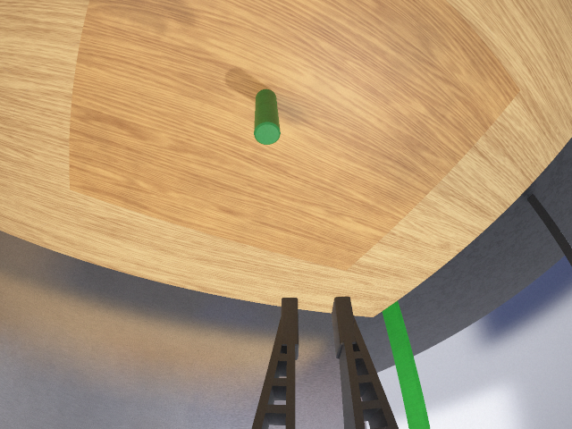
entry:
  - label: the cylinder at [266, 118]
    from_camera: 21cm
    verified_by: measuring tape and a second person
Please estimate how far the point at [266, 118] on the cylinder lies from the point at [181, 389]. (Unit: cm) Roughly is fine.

52

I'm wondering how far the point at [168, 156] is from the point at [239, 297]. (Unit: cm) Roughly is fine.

33

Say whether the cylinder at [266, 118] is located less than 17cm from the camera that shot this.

no

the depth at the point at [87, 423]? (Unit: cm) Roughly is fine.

32

